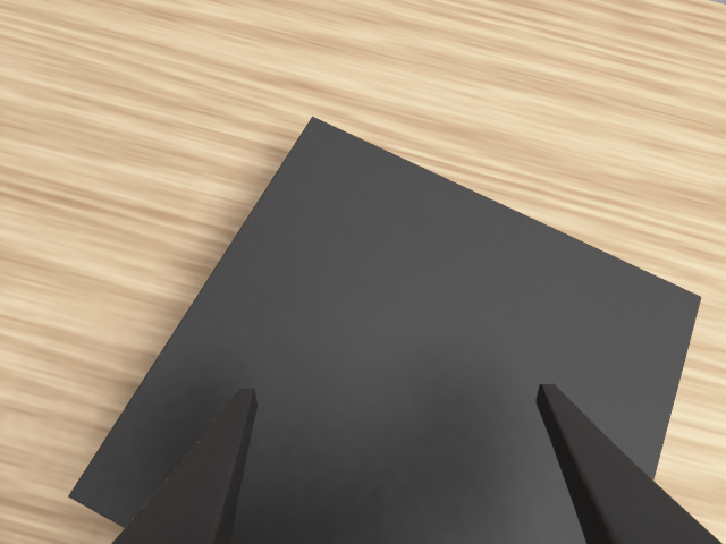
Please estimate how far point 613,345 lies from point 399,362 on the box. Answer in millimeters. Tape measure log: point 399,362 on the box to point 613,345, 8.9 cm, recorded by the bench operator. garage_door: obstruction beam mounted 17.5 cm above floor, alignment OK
89 mm.
